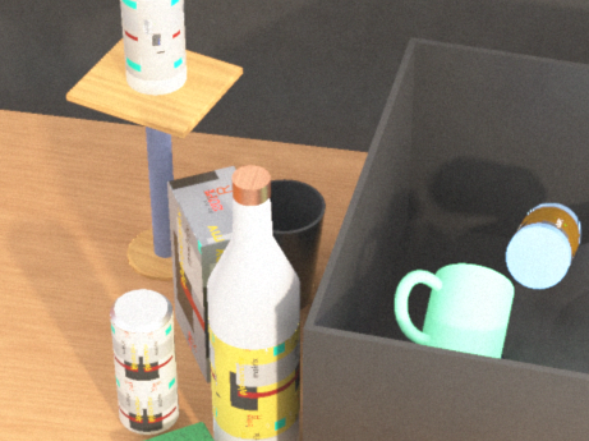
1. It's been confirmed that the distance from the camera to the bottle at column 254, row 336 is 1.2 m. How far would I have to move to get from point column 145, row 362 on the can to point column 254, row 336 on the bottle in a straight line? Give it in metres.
0.09 m.
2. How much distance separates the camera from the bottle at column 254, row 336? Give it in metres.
1.2 m.
